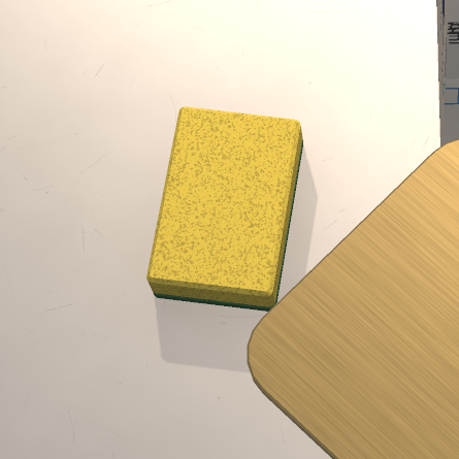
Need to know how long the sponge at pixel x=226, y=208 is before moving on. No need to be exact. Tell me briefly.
Somewhere around 10 centimeters.
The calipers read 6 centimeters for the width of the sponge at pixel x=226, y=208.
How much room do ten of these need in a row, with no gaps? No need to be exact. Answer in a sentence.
Going by the figure you gave, it's 60 centimeters.
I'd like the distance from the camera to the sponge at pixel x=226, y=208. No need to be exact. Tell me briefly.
74 centimeters from the camera.
